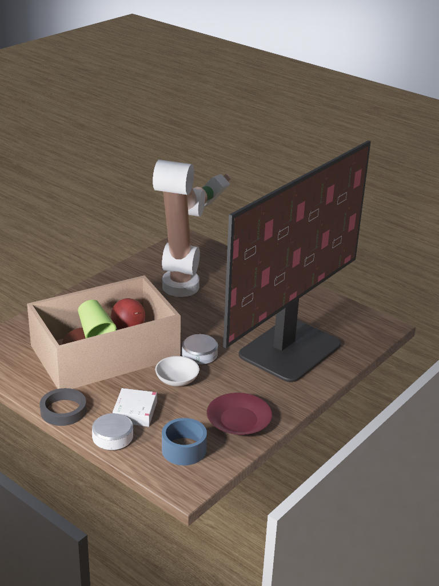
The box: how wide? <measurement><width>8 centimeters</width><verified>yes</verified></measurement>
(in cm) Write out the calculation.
Actual size = 8.0 cm (as stated)
Answer: 8.0 cm
